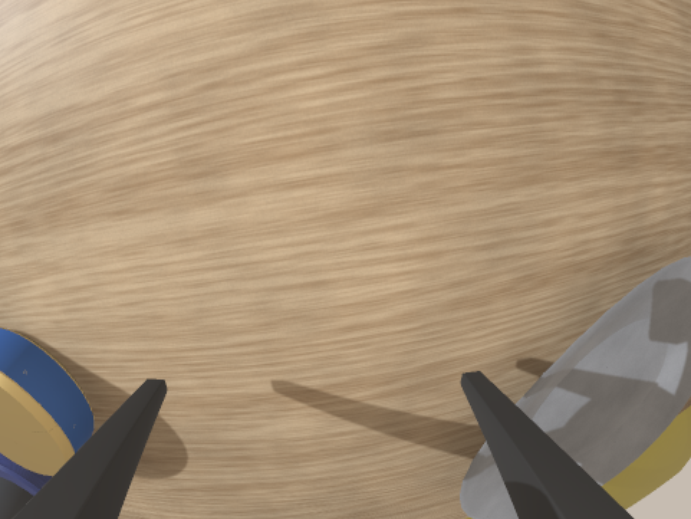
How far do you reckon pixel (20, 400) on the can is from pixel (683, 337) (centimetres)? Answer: 37.8
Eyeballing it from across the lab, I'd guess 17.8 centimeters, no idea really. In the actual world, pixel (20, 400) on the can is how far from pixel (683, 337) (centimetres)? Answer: 37.8
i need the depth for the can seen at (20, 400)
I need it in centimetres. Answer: 10.5
